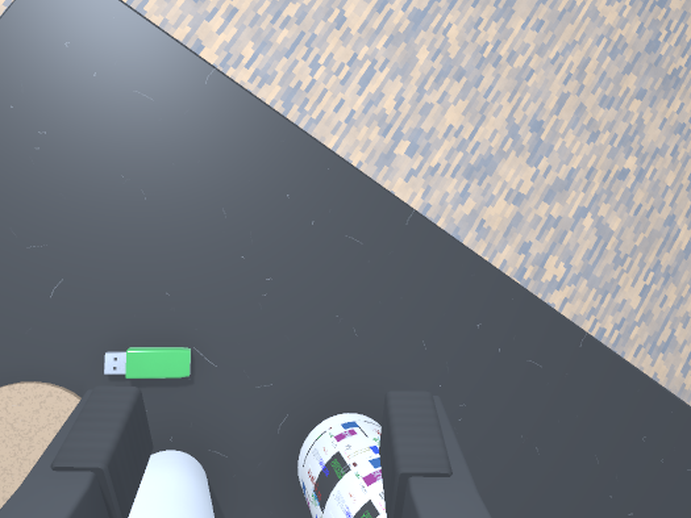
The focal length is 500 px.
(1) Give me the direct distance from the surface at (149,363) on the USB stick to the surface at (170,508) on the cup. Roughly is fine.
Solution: approx. 0.09 meters
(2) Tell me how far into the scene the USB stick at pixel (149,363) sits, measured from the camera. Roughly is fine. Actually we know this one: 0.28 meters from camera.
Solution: 0.28 meters
